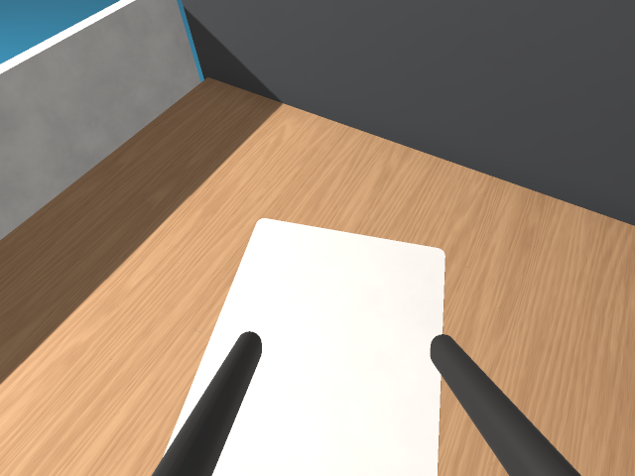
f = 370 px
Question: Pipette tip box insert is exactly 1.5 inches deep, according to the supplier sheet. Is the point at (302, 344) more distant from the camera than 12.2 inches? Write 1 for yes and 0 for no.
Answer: 1

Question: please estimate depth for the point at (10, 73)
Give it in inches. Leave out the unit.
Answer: 18.4

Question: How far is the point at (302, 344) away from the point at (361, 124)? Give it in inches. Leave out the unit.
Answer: 14.4

